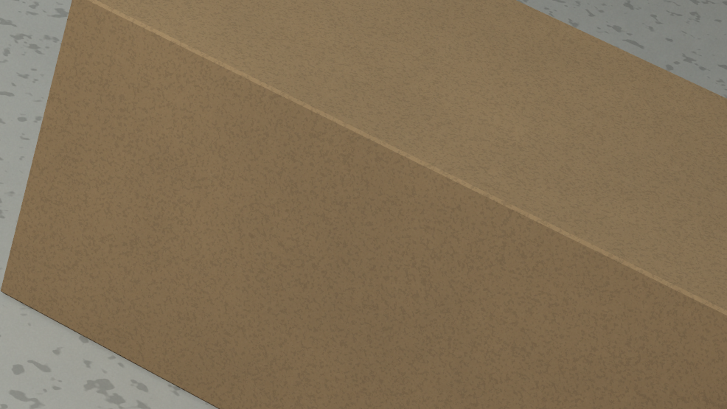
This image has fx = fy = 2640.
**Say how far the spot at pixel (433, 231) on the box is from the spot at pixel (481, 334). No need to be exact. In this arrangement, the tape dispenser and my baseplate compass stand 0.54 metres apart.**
0.03 metres

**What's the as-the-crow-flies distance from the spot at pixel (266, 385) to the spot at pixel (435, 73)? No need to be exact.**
0.1 metres

